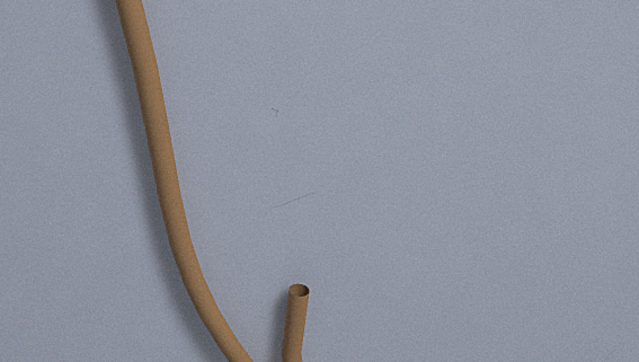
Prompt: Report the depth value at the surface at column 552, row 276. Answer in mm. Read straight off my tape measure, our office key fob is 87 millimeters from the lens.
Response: Along the camera's viewing axis, the surface at column 552, row 276 is 246 millimeters out.

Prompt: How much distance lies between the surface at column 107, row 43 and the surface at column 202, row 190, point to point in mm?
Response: A string stretched from the surface at column 107, row 43 to the surface at column 202, row 190 would measure 47 millimeters.

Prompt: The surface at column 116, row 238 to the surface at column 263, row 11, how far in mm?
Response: Measured point to point, the surface at column 116, row 238 and the surface at column 263, row 11 are 76 millimeters apart.

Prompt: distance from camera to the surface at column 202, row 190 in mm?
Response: The surface at column 202, row 190 sits 219 millimeters from the camera.

